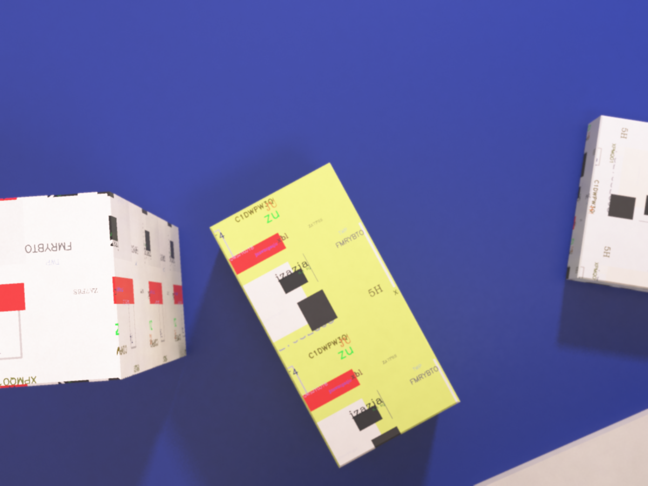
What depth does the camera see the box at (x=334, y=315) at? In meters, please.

0.549

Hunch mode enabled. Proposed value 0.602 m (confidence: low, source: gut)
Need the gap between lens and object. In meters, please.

0.549

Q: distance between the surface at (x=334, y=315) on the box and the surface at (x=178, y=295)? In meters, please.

0.098

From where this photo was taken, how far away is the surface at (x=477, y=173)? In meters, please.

0.63

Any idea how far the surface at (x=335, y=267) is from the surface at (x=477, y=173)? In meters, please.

0.119

